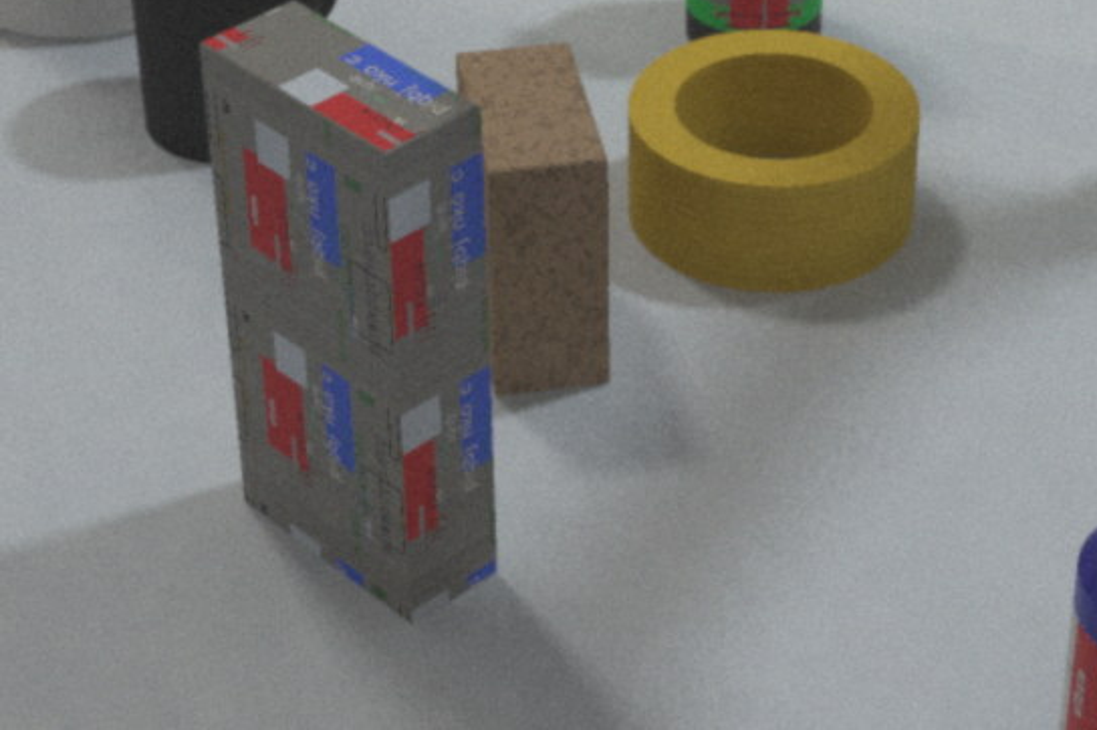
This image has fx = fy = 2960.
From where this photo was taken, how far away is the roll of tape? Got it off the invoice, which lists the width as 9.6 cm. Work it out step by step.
True size ≈ 9.6 cm (as stated)
Endpoints: (628, 161), (916, 161)
Apparent size = 916 - 628 = 288 px
Distance = focal length × true size / apparent size = 2960 × 9.6 / 288 = 98.7 cm
